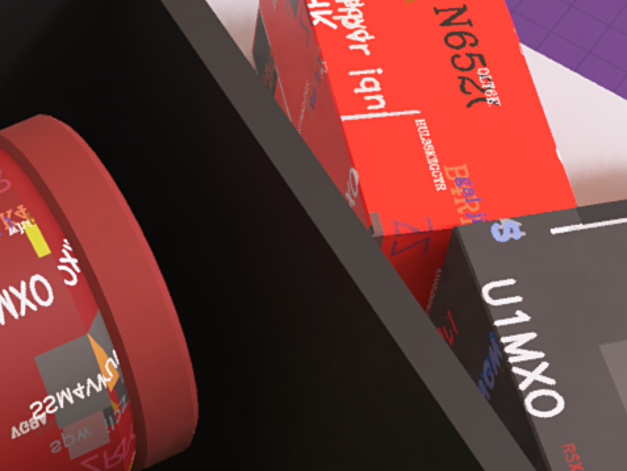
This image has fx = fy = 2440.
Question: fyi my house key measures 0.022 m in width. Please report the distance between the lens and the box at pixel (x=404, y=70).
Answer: The camera is 0.729 m from the box at pixel (x=404, y=70).

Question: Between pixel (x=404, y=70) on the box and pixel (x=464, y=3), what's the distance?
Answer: Estimated: 0.035 m.

